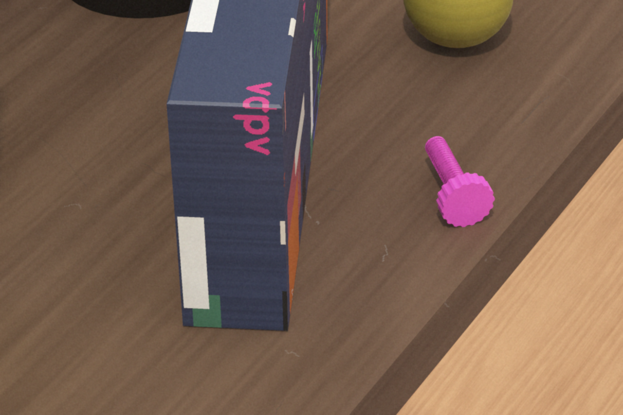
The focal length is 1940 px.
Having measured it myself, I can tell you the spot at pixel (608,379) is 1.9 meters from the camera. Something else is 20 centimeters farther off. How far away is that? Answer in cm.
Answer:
210
